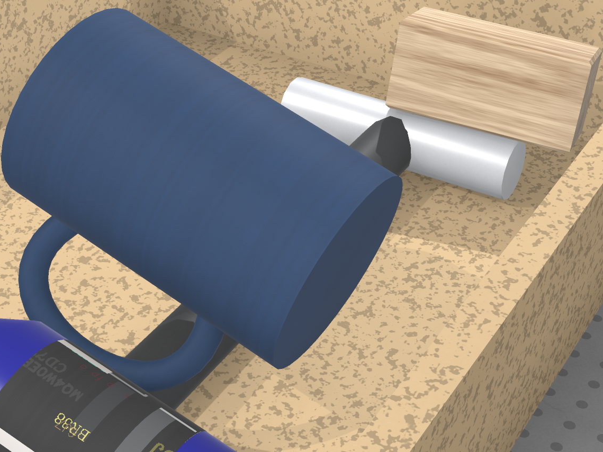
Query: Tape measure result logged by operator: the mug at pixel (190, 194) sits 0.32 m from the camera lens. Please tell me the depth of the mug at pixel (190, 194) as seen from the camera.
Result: 0.32 m
